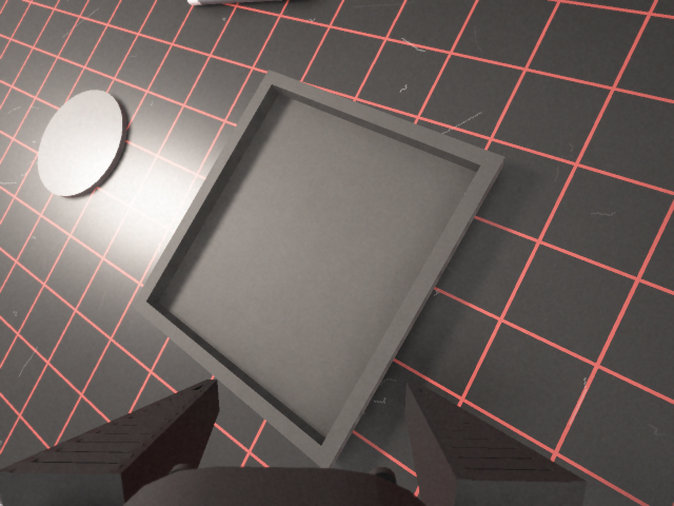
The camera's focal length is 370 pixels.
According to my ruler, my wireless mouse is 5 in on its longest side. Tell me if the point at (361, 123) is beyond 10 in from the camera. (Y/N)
N
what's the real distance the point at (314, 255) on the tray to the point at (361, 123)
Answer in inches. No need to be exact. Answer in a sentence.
The distance is about 3 in.
